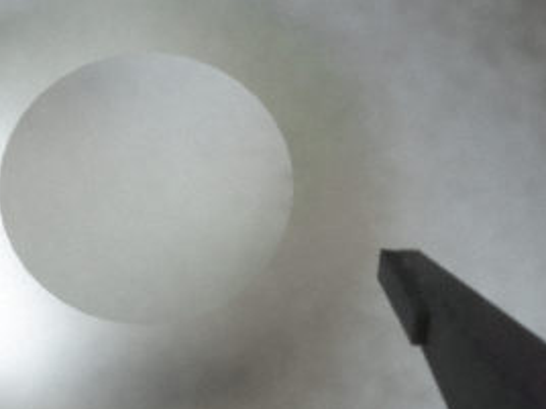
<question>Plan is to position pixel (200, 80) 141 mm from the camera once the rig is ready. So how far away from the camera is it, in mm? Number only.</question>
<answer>170</answer>
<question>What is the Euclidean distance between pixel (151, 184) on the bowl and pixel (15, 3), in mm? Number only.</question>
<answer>53</answer>
